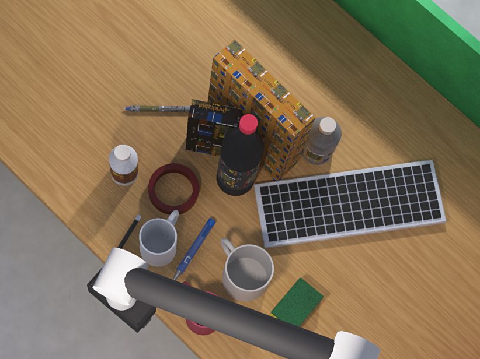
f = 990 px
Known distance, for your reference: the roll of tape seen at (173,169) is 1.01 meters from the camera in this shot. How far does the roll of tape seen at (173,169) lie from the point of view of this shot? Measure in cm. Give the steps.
Depth ≈ 101.0 cm (as stated)
No estimate is needed, so the answer is 101.0 cm.
